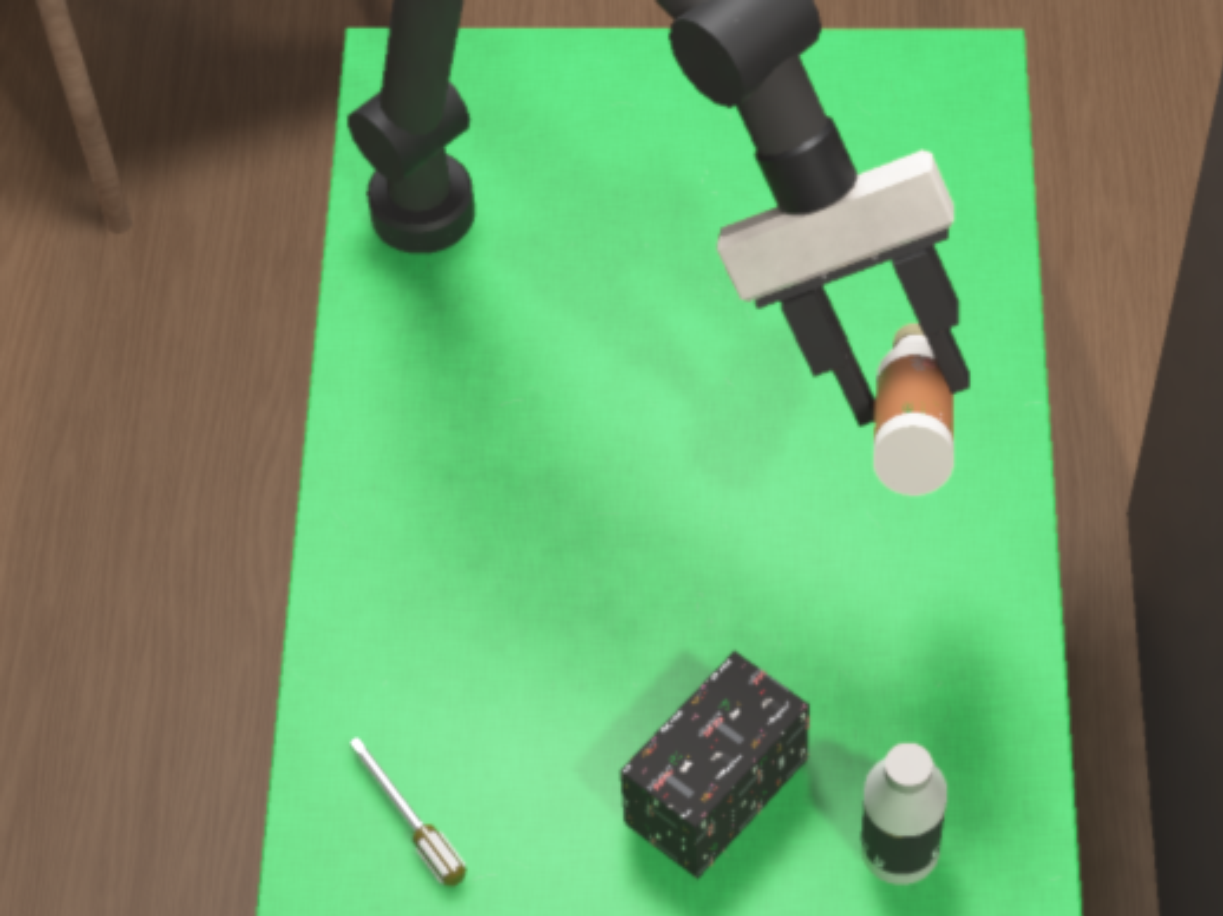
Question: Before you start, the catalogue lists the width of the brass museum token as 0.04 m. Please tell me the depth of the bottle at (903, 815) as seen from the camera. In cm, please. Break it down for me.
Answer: Physical size: about 5.2 cm
Endpoints: (862, 809), (942, 817)
Apparent size = sqrt((942 - 862)^2 + (817 - 809)^2) = 80 px
Focal length: about 2800 px
Depth = focal length * physical size / apparent size = 2800 * 5.2 / 80 = 182.0 cm
